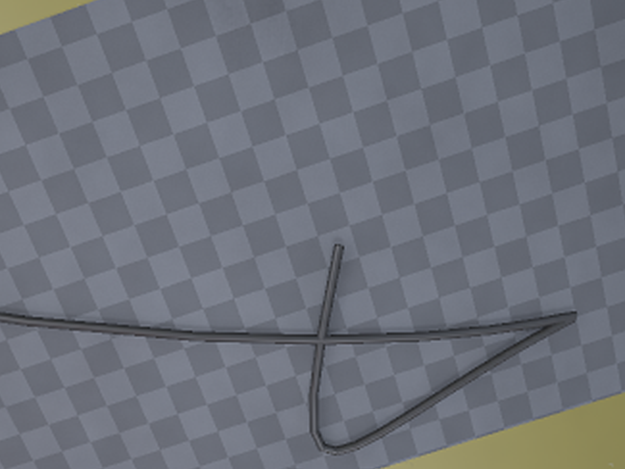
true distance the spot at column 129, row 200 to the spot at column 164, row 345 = 71 millimetres
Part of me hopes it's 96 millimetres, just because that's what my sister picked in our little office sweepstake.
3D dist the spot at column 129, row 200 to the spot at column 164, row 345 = 71 millimetres
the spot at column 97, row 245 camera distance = 258 millimetres
